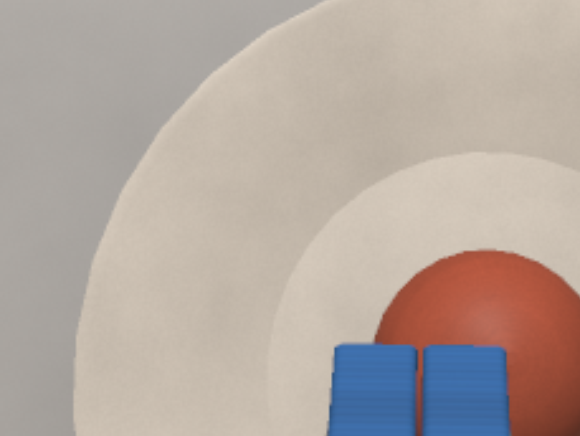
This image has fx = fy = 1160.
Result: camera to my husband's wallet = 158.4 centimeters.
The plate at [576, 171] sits 30.4 centimeters from the camera.
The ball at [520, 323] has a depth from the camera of 24.3 centimeters.
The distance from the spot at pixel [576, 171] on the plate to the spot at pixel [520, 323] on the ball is 7.5 centimeters.
